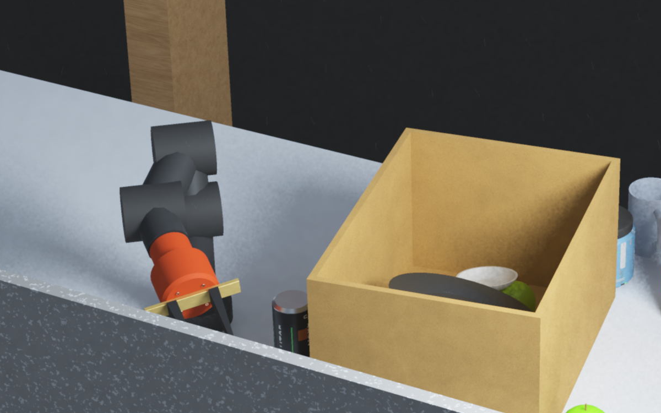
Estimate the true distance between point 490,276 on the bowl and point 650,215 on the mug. 0.27 metres
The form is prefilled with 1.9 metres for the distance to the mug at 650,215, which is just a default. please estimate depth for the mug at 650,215 3.46 metres
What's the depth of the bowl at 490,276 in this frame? 3.35 metres
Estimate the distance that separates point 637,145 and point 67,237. 2.16 metres
